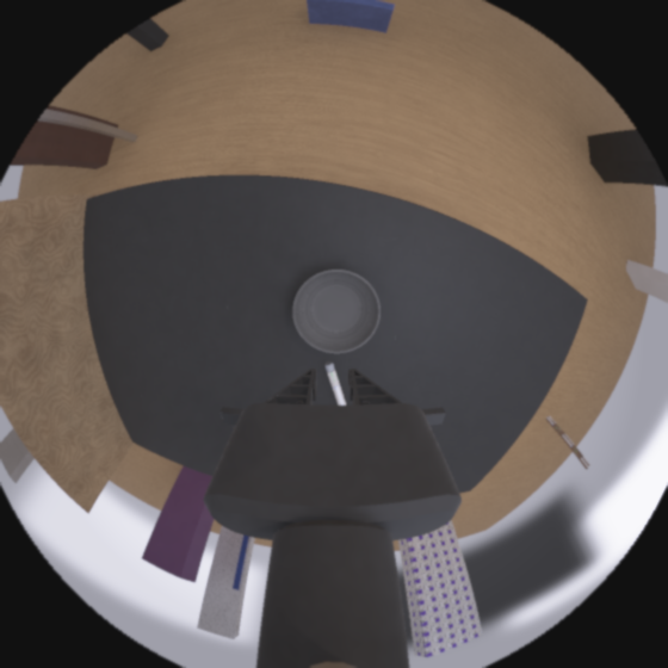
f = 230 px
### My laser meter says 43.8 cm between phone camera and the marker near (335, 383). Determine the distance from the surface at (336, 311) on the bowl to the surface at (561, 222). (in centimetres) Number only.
184.3

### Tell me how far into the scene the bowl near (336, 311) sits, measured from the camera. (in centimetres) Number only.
39.3

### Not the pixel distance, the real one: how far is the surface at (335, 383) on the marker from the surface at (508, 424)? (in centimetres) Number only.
60

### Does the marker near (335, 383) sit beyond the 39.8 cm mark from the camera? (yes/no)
yes

